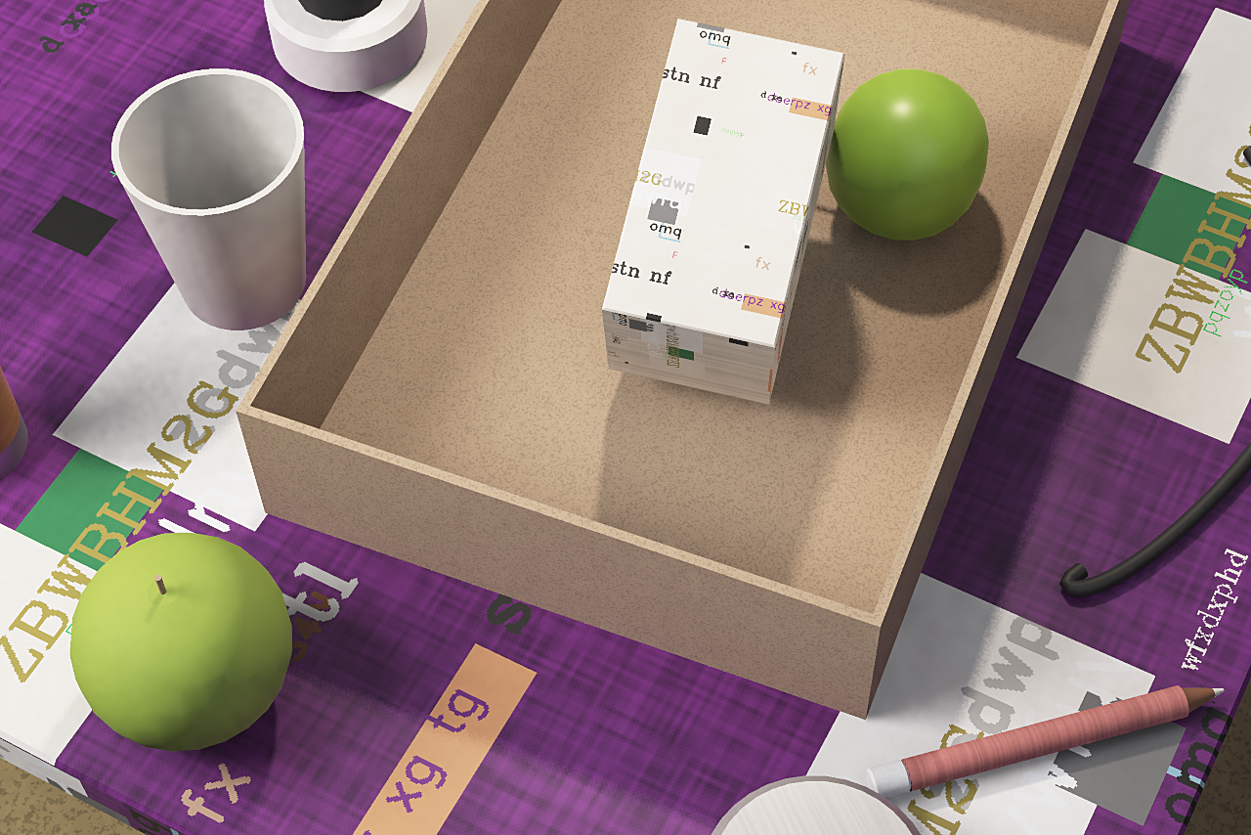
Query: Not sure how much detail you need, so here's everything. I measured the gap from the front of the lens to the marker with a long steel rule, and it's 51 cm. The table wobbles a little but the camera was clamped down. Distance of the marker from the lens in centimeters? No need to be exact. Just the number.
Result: 51
